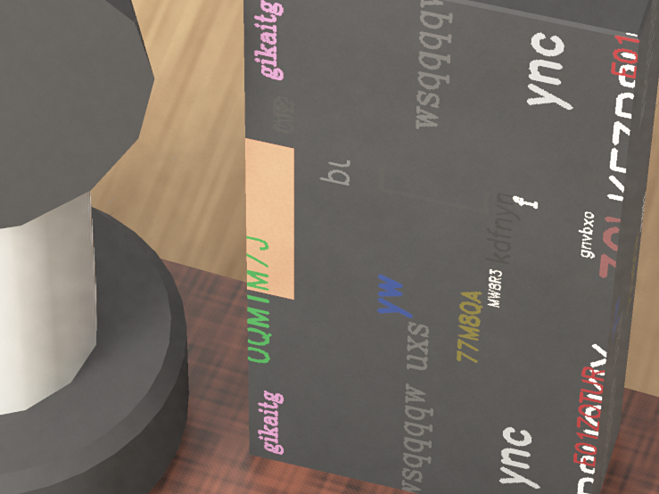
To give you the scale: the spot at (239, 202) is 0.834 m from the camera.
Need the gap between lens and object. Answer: 0.834 m
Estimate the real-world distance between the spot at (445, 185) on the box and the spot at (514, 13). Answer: 0.053 m
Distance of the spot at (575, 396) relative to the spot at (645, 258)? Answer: 0.101 m
